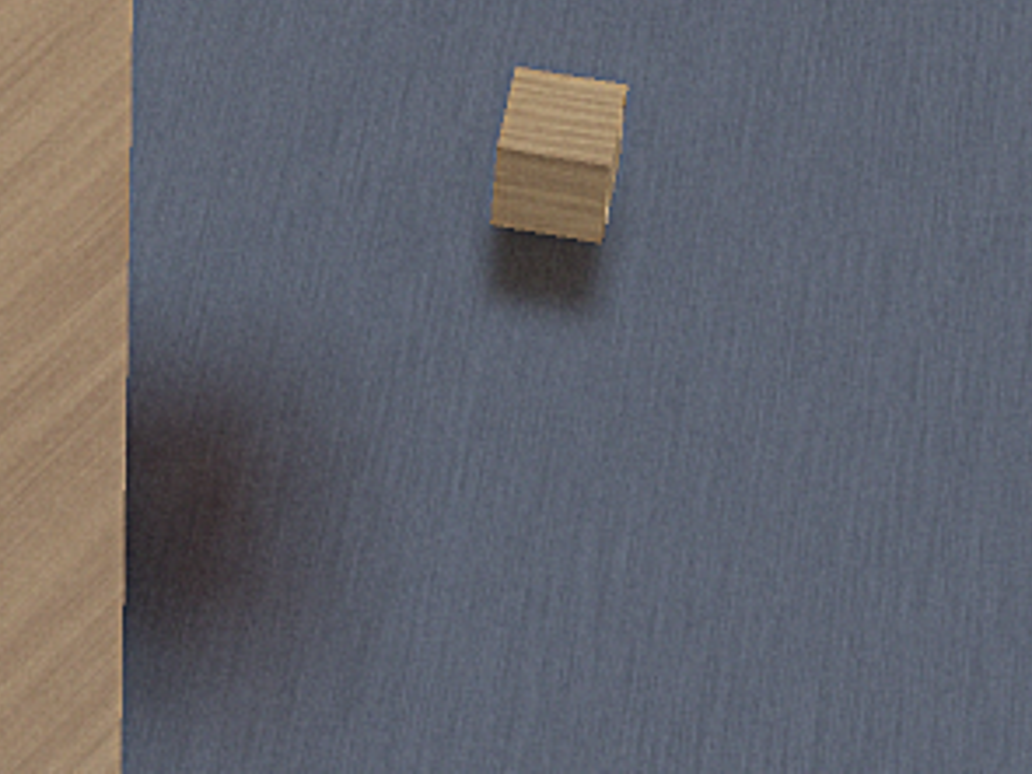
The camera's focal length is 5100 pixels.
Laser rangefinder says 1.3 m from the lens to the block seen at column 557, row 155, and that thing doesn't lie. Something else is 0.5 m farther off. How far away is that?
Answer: 1.8 m.
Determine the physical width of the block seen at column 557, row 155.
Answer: 0.03 m.
